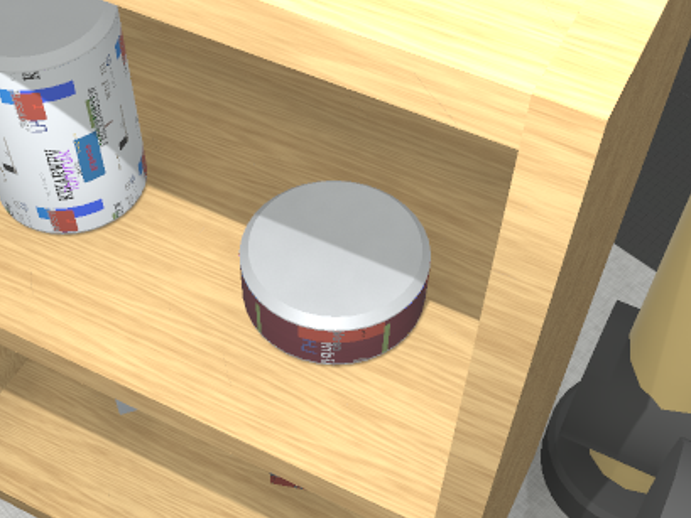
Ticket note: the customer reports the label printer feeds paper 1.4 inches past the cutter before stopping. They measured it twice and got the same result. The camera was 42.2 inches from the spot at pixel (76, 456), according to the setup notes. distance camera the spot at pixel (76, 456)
42.2 inches

